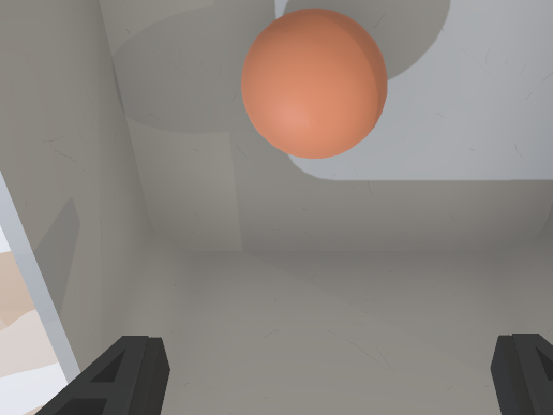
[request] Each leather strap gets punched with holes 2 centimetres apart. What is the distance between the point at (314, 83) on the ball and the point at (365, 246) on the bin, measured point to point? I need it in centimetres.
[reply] 10.2 cm
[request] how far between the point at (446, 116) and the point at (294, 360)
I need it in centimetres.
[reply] 9.8 cm
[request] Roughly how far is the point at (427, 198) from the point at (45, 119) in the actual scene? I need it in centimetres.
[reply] 13.8 cm
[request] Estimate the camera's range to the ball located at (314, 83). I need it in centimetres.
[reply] 16.9 cm
